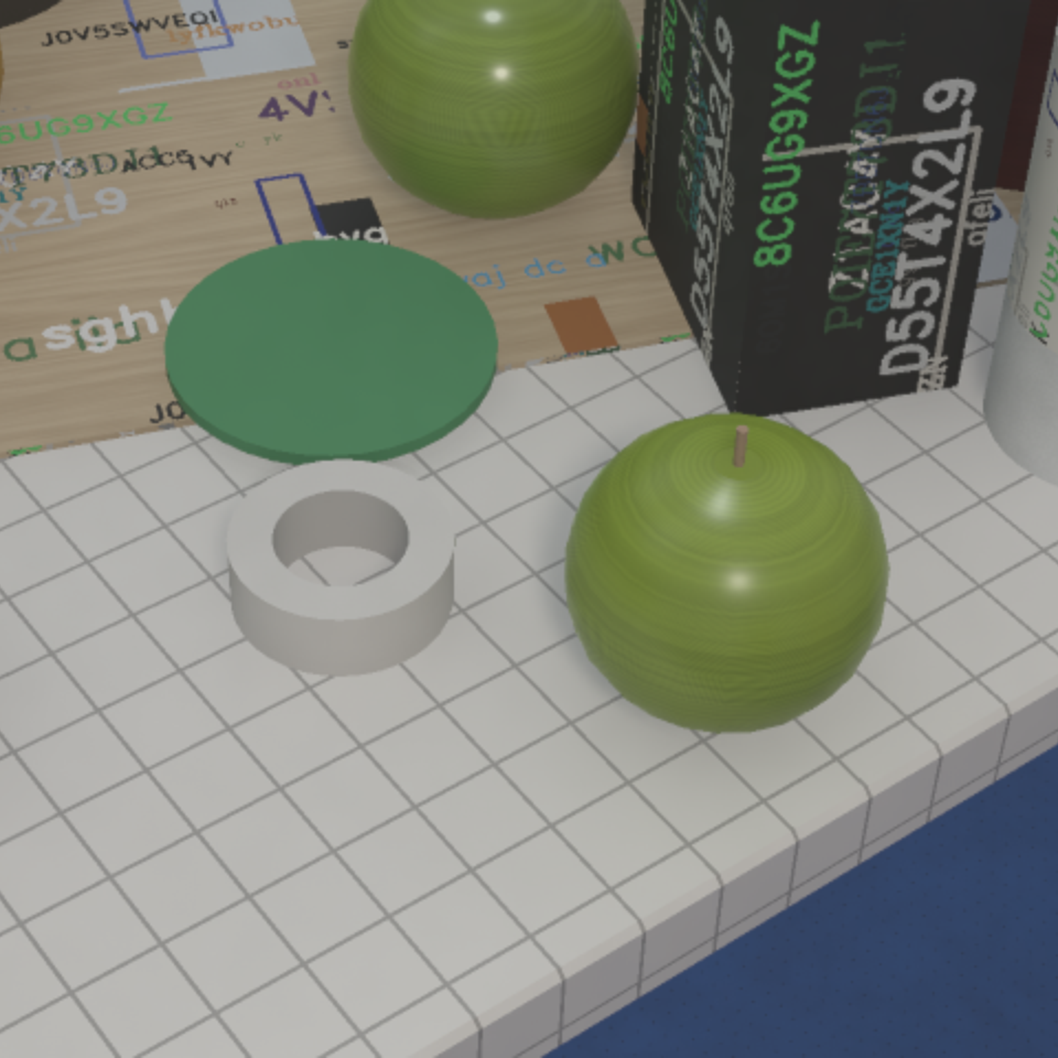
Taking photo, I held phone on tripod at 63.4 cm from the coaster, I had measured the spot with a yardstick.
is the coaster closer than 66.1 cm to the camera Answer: Yes
